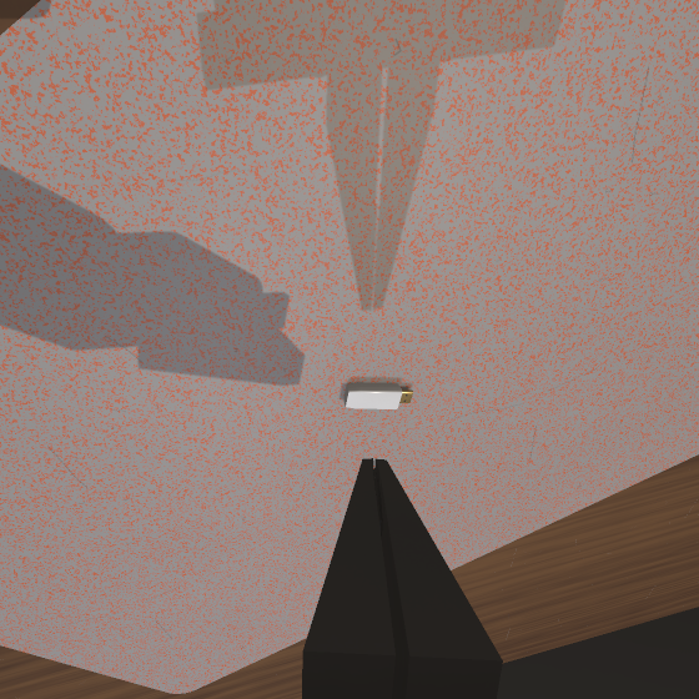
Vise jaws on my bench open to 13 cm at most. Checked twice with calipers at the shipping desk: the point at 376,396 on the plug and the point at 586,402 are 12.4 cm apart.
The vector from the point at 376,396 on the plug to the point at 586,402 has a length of 12.4 cm.
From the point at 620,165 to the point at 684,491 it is 26.9 cm.
